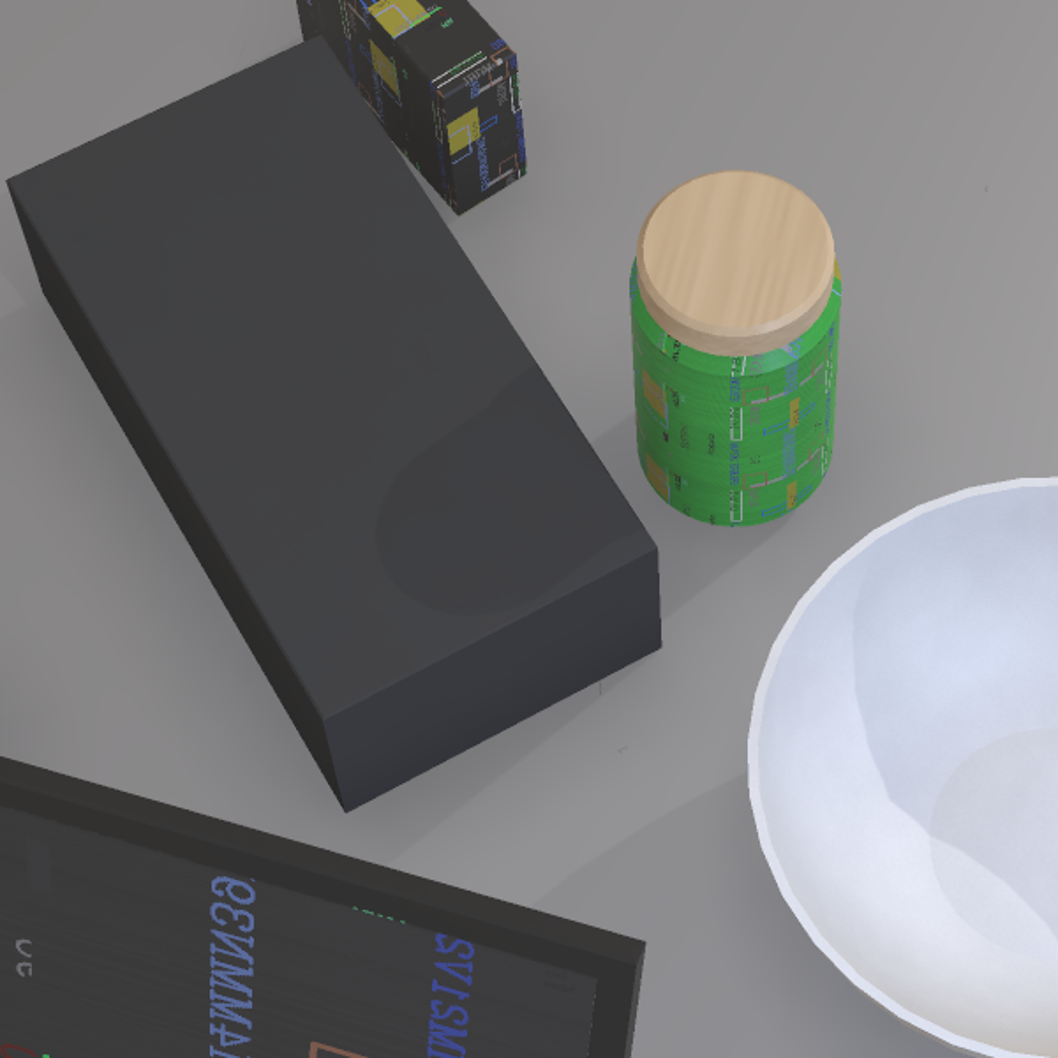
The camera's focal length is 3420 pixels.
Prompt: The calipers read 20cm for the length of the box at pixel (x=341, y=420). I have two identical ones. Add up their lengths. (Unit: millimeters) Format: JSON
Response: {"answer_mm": 400}

